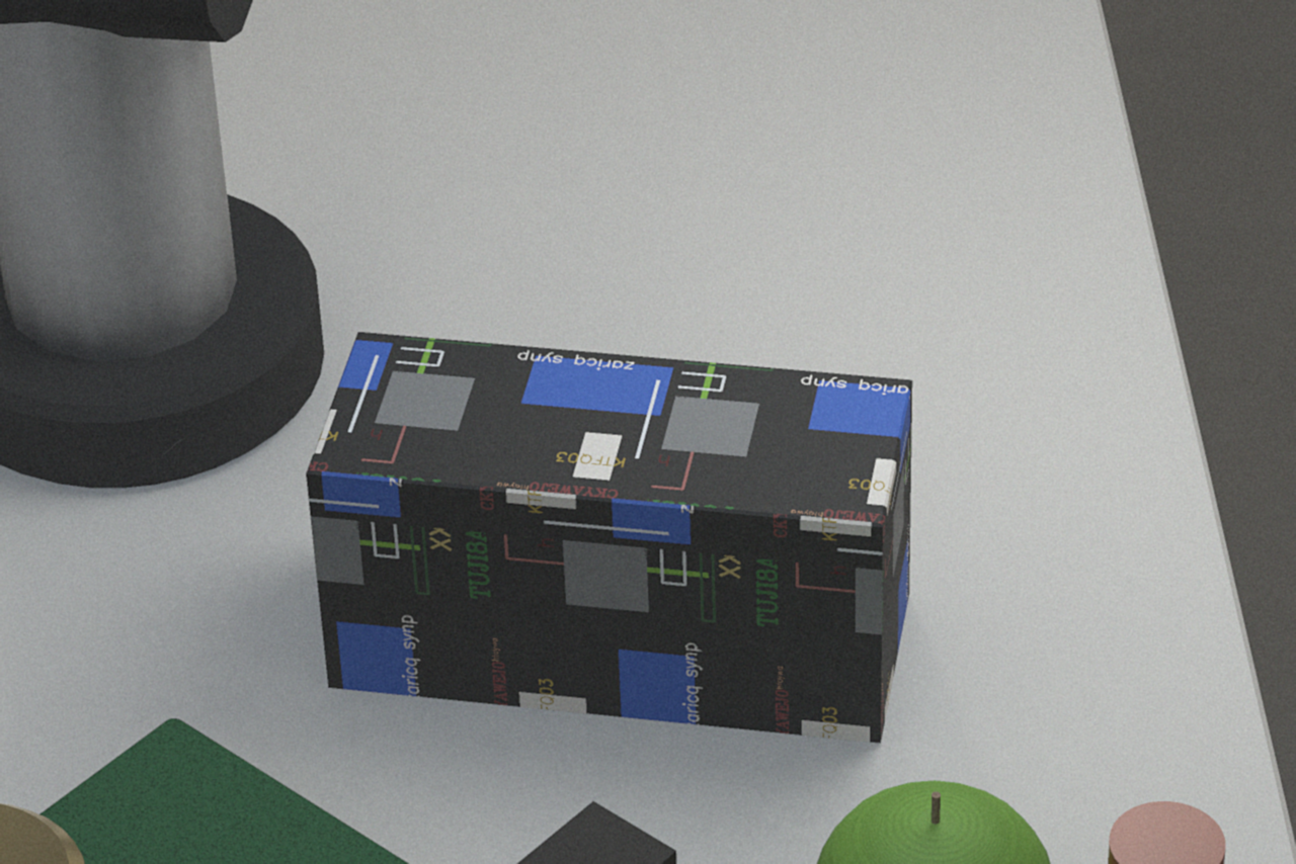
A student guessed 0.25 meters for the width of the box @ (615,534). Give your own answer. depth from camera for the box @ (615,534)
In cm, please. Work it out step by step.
Real span ≈ 11.0 cm
Edges: (591, 713), (623, 355)
Span in the image = √((623 - 591)² + (713 - 355)²) = 359 px
Focal length ≈ 4220 px
Distance from the camera = focal length × real span / span in the image = 4220 × 11.0 / 359 = 129.3 cm
